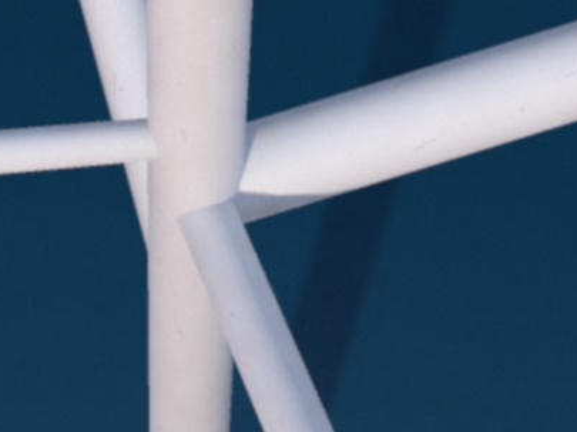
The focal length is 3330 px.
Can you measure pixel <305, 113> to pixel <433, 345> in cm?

About 33.6 cm.

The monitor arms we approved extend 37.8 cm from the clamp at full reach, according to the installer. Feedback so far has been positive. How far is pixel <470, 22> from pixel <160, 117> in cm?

About 39.7 cm.

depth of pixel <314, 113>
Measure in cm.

About 42.1 cm.

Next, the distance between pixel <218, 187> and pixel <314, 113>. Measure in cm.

About 1.8 cm.

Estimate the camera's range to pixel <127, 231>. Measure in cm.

About 76.2 cm.

